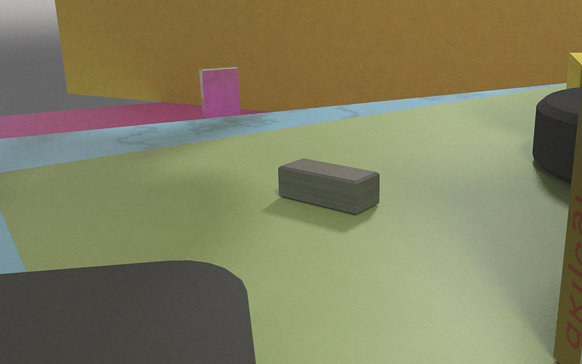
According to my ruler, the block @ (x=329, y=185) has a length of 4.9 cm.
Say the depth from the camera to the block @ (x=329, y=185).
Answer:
Roughly 28 cm.
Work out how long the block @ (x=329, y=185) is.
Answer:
4.9 cm.
